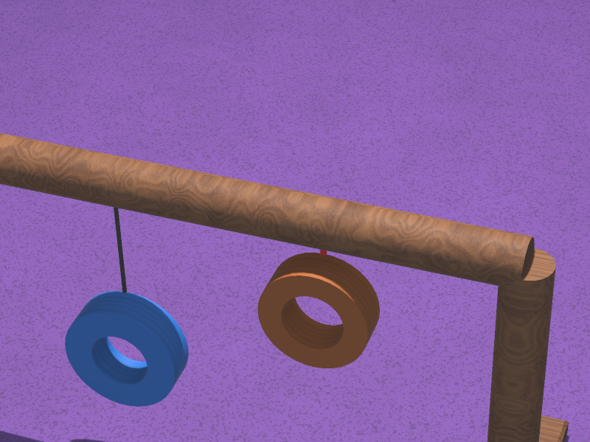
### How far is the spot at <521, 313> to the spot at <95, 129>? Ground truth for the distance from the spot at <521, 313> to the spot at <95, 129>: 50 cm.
50 cm

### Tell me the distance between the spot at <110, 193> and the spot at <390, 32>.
52.3 cm

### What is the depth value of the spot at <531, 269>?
72.7 cm

